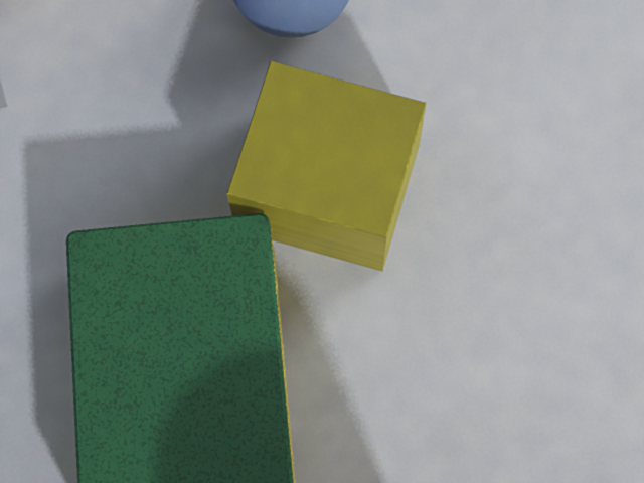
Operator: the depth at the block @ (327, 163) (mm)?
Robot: 431
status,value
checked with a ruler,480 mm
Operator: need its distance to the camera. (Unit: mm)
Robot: 480
